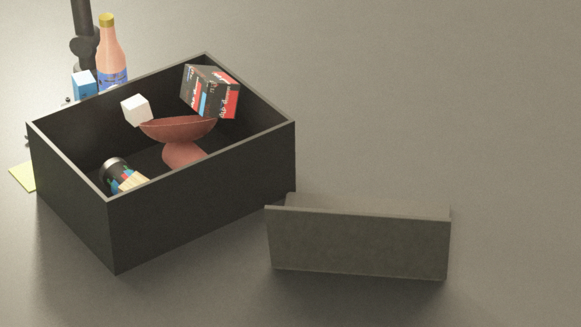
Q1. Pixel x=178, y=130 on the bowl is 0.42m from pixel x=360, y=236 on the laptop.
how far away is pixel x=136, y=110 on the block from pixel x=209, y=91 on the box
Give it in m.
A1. 0.16 m

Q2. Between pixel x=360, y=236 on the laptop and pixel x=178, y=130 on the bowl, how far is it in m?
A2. 0.42 m

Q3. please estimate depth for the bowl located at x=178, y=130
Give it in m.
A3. 2.56 m

